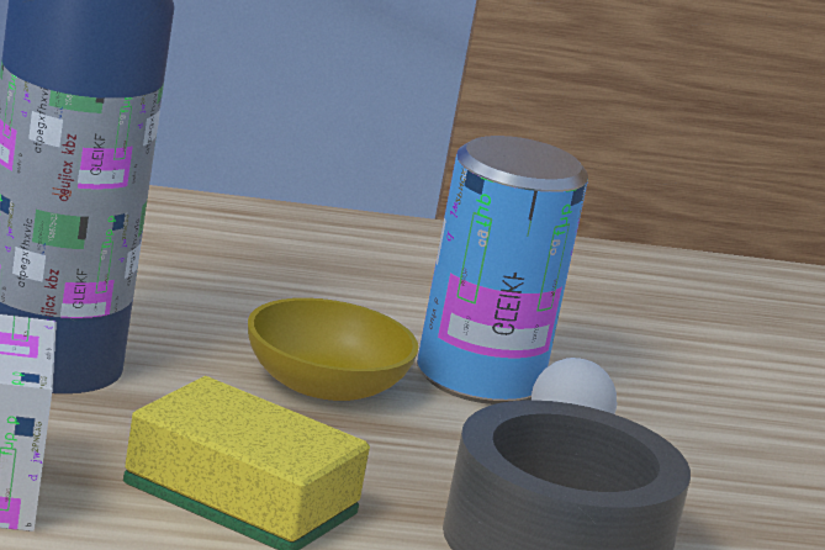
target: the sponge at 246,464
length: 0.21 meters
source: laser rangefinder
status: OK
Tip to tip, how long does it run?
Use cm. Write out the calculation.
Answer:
Real size = 21.0 cm (from the question)
No estimate is needed, so the answer is 21.0 cm.
